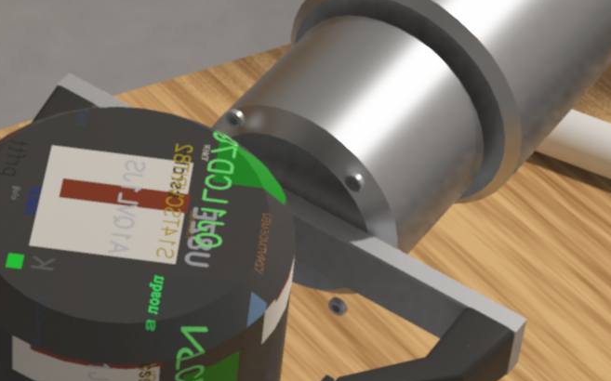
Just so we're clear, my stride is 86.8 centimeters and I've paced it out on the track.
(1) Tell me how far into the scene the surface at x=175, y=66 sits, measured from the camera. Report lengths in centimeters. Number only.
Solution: 296.5
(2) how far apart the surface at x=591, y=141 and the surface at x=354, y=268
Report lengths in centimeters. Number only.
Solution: 68.7
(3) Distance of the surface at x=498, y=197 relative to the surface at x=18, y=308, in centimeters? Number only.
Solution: 77.5
